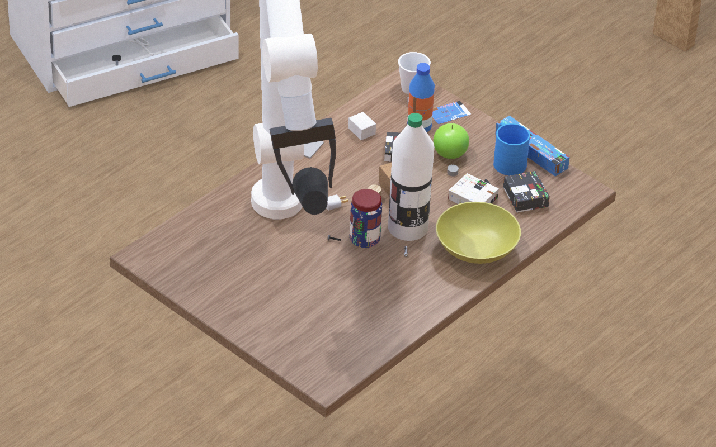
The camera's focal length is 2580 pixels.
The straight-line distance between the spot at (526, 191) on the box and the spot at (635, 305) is 1.2 m.
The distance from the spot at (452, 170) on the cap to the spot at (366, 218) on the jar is 0.3 m.
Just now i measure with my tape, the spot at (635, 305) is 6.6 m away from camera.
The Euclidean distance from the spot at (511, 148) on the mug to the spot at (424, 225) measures 0.3 m.
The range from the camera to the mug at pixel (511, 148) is 5.5 m.
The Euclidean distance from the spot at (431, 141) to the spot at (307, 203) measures 0.4 m.
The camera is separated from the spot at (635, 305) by 6.6 m.
